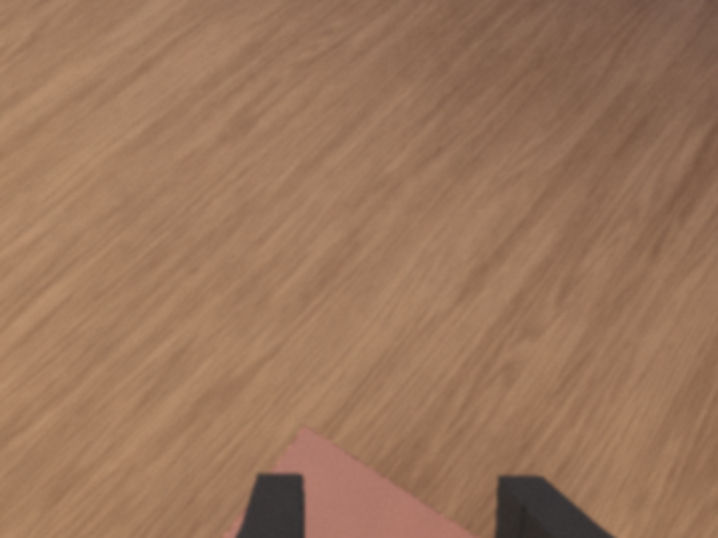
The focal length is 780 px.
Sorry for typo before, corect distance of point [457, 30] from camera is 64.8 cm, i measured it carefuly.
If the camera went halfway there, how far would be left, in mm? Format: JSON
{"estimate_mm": 324}

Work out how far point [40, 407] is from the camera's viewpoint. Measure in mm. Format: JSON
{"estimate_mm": 450}

